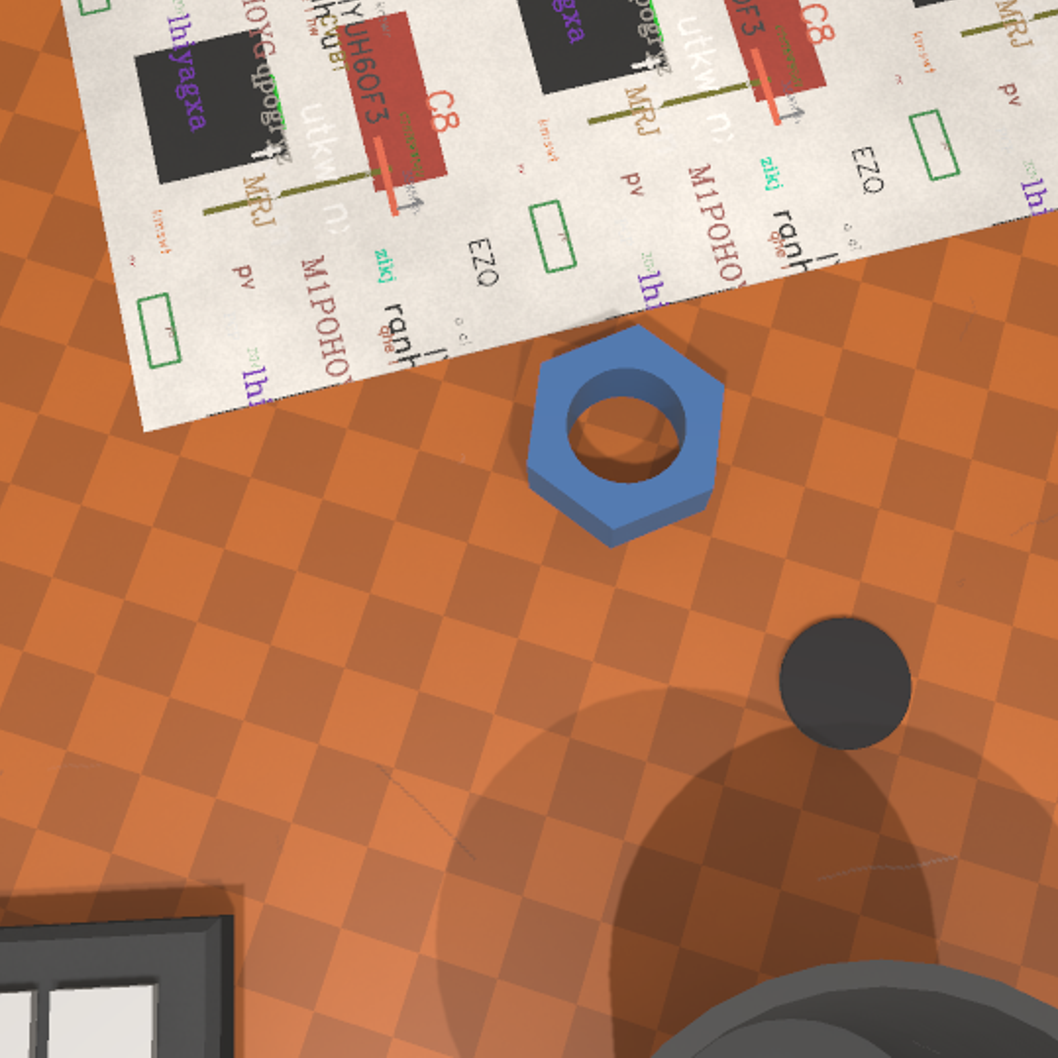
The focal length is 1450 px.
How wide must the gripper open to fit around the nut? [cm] roughly 3.2 centimeters
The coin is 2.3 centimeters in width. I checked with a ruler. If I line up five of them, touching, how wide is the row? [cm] 11.5 centimeters
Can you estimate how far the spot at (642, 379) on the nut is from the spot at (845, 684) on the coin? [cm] roughly 6.5 centimeters
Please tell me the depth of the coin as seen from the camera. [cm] roughly 25.7 centimeters
